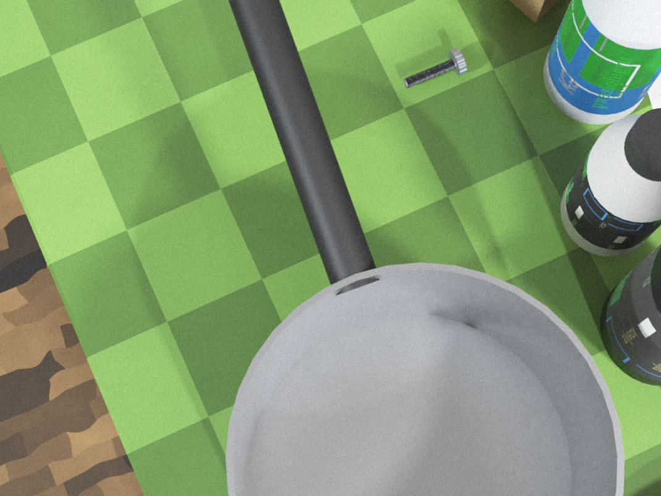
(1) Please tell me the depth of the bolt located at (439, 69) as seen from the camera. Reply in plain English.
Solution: The bolt located at (439, 69) sits about 26.8 in away.
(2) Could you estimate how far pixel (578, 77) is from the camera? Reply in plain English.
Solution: 25.1 in, roughly.
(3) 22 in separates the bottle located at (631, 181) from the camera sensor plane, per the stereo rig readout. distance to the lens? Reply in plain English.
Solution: It's 22 in away.
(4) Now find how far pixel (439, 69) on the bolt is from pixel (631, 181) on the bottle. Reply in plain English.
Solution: 5.5 in
